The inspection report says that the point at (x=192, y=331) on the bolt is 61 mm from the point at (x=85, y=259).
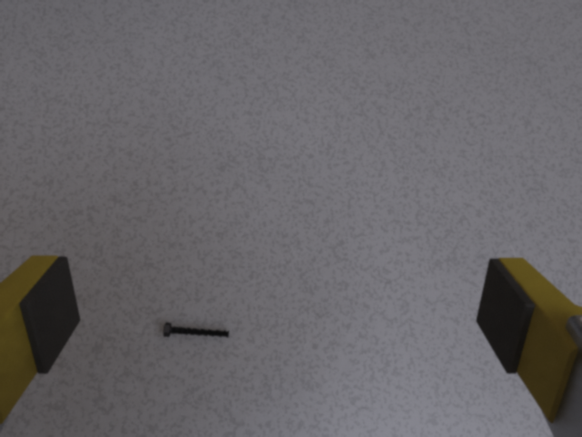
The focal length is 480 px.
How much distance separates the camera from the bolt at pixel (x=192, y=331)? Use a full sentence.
In camera coordinates, the bolt at pixel (x=192, y=331) has a depth of 212 mm.
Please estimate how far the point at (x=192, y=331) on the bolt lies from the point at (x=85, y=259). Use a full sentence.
Measured point to point, the point at (x=192, y=331) on the bolt and the point at (x=85, y=259) are 61 mm apart.
